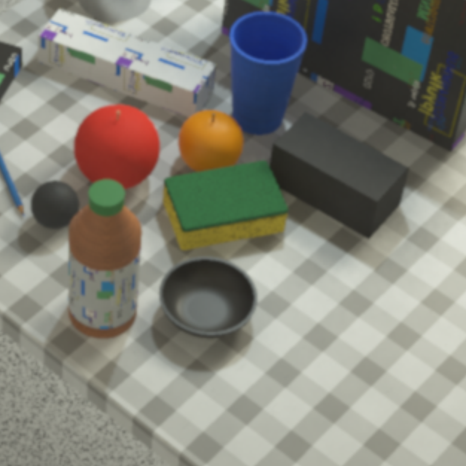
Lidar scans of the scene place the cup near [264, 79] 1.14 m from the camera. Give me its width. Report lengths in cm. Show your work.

Distance from the camera ≈ 114.0 cm (given)
Endpoints: (231, 73), (297, 73)
Size in pixels = 297 - 231 = 66 px
Focal length ≈ 1560 px
Actual size = distance from the camera · size in pixels / focal length = 114.0 · 66 / 1560 = 4.8 cm
